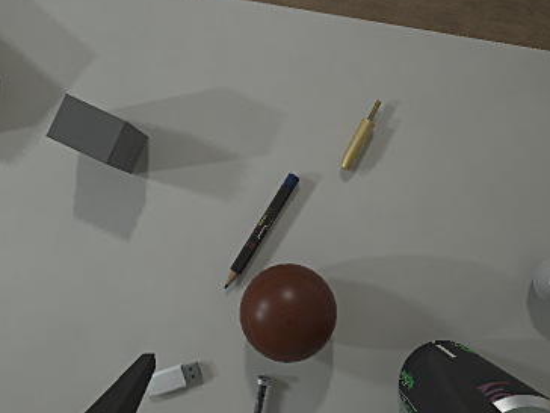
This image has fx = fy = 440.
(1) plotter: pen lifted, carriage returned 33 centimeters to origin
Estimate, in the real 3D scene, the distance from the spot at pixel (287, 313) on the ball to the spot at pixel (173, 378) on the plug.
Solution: 11.9 centimeters.
